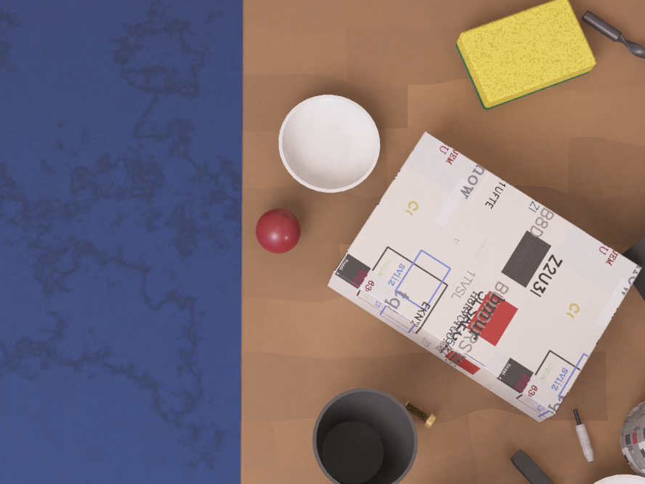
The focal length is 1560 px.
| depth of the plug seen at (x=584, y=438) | 1.34 m. |
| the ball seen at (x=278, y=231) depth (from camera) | 1.34 m. |
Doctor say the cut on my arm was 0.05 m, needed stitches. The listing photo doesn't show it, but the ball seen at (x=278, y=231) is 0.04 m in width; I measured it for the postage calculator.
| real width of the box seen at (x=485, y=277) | 0.22 m. |
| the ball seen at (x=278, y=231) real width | 0.04 m. |
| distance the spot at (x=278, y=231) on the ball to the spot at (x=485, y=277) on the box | 0.19 m. |
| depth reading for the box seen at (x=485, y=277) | 1.35 m. |
